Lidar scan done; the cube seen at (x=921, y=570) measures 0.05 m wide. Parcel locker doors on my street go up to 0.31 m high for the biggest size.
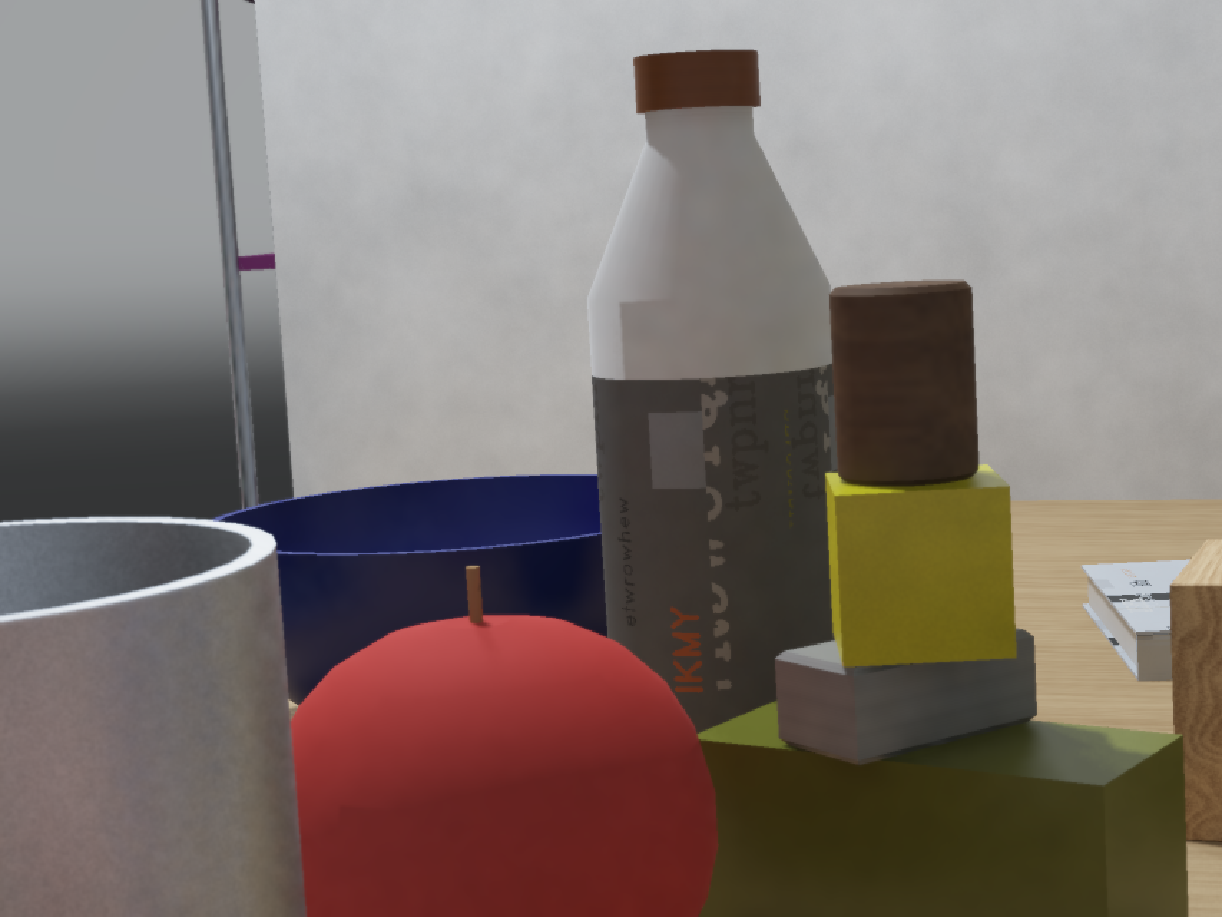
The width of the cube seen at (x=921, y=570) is 0.05 m.
